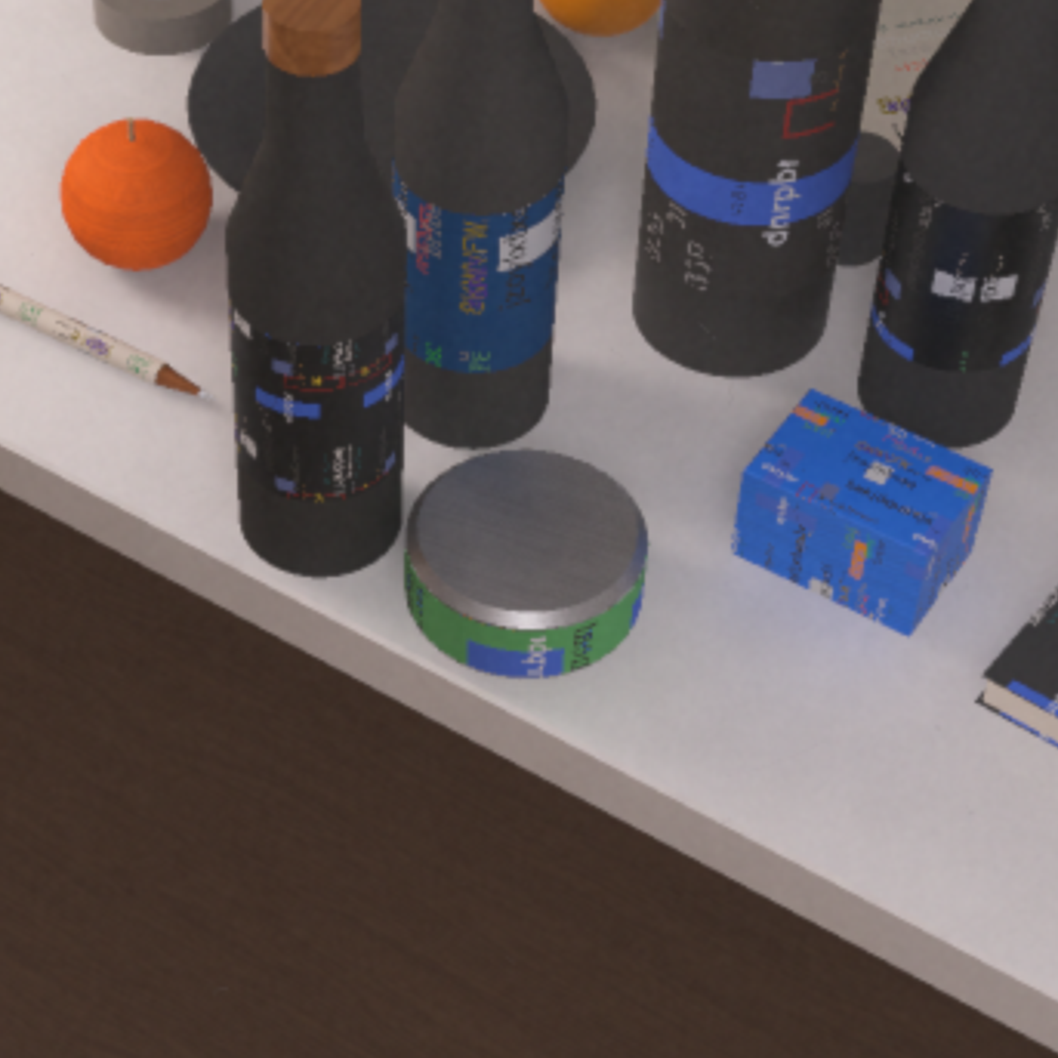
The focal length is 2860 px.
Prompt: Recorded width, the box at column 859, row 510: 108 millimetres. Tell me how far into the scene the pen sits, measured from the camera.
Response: 1449 millimetres

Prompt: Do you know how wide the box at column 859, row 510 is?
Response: 108 millimetres

